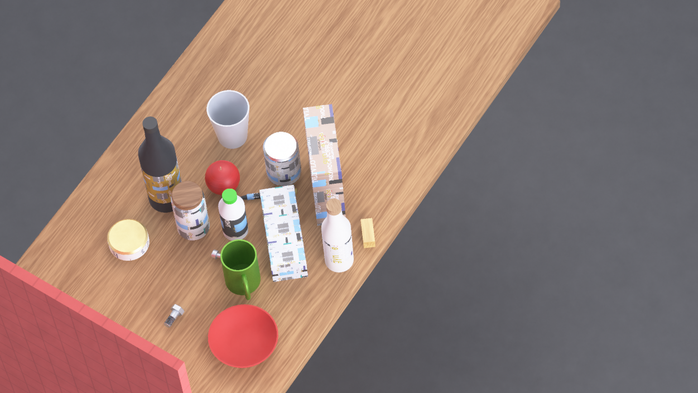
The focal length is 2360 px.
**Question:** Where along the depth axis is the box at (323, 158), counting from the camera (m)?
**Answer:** 4.77 m.

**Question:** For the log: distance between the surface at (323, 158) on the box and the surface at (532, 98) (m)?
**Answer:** 1.46 m.

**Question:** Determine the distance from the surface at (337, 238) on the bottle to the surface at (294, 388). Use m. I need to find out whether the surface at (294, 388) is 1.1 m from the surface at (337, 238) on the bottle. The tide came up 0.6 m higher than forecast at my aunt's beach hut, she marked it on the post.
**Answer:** 1.06 m.

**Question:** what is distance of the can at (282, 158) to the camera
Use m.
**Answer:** 4.89 m.

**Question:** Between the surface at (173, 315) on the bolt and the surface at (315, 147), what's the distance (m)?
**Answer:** 0.45 m.

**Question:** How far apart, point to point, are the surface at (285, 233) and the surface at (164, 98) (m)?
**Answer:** 0.47 m.

